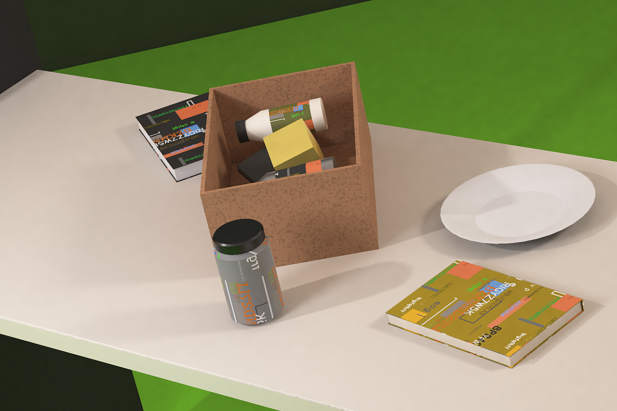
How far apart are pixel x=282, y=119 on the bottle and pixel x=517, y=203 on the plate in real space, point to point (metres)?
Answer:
0.34 m
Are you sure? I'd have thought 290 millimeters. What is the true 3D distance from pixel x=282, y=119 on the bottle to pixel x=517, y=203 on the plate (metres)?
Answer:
0.34 m
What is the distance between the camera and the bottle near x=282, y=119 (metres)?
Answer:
2.66 m
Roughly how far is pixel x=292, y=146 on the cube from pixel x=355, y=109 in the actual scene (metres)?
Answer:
0.1 m
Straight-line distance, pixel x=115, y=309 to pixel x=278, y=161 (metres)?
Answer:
0.28 m
